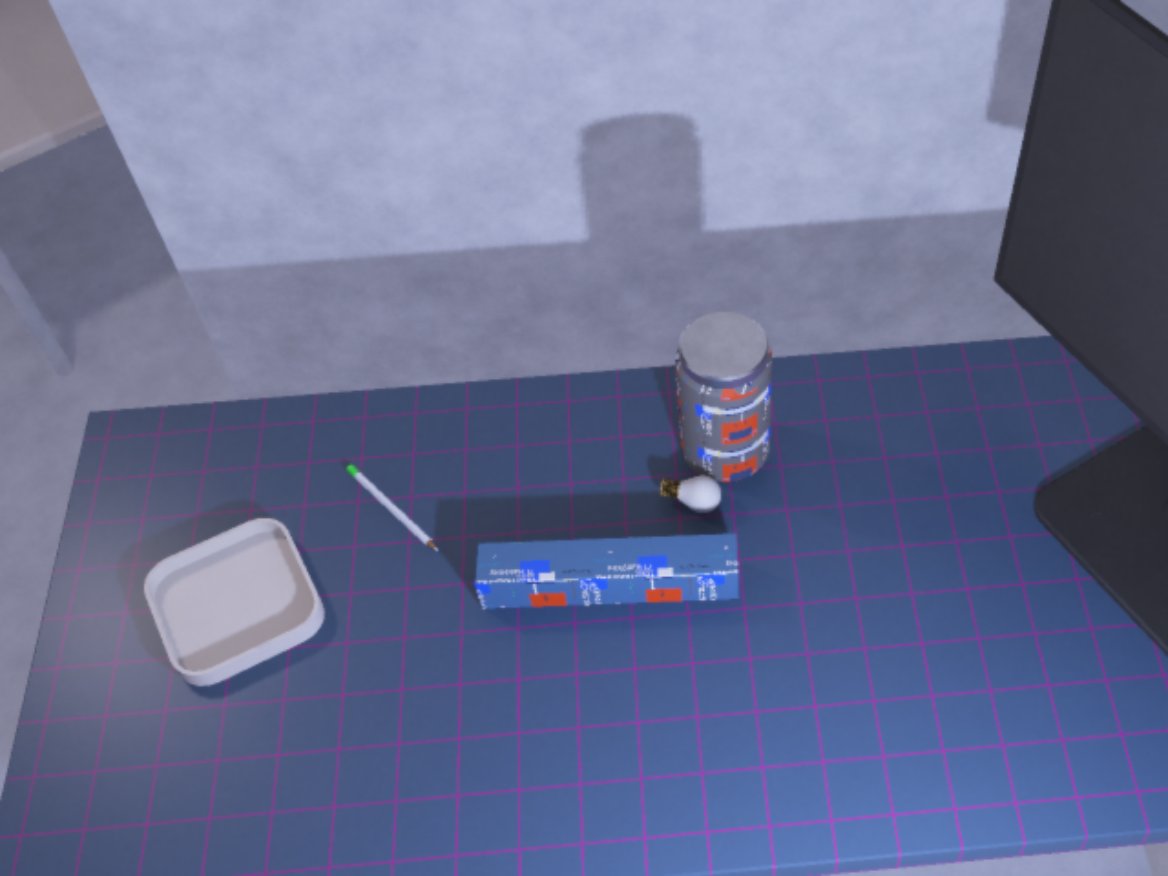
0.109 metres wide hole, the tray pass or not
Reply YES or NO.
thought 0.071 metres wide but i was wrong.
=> NO
